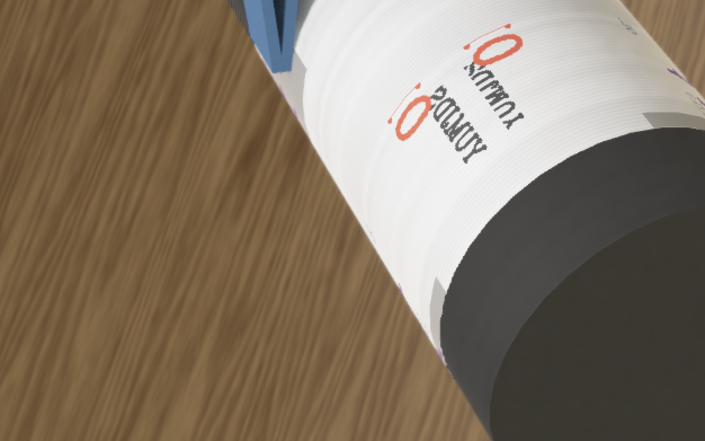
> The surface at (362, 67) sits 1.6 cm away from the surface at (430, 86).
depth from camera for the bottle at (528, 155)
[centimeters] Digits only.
25.5
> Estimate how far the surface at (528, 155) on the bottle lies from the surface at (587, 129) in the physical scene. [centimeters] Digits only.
0.9
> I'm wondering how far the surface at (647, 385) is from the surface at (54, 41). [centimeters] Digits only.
131.7
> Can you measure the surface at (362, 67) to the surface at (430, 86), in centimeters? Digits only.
1.6
